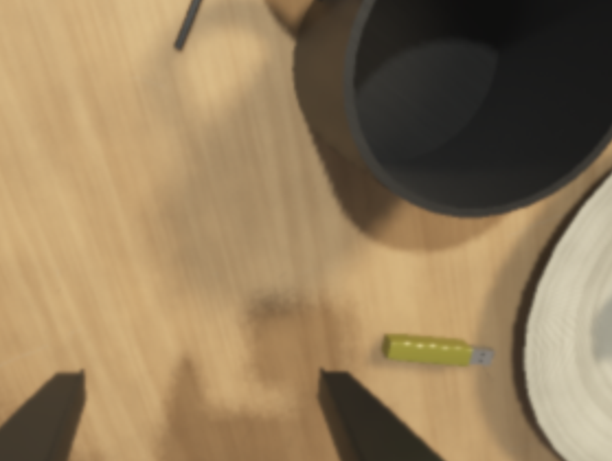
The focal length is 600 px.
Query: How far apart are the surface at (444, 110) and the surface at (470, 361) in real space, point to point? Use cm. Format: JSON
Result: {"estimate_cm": 12.2}
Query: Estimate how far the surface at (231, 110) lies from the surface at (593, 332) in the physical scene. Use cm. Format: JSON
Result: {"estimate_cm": 20.8}
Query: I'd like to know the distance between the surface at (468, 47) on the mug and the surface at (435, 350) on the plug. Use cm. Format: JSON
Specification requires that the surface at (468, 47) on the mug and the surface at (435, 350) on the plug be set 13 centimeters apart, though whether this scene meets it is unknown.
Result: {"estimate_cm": 13.7}
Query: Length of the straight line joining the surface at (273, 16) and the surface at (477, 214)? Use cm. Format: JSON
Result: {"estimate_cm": 11.8}
